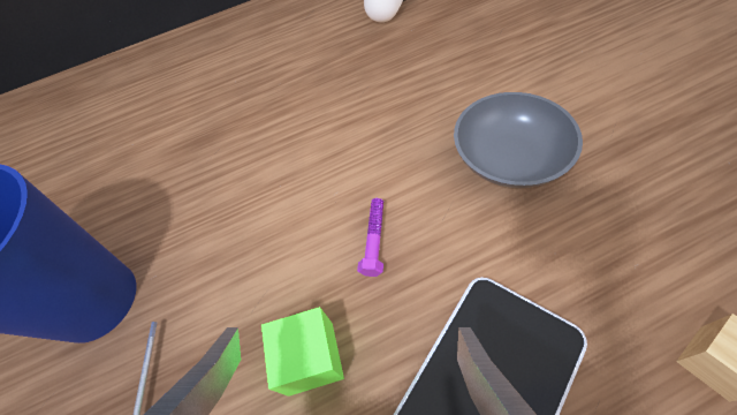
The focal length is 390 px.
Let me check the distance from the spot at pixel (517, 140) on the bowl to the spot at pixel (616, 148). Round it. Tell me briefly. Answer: It's about 3 inches.
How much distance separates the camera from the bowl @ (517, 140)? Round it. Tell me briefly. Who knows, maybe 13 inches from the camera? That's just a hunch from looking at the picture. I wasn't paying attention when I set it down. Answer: I'd estimate 12 inches.
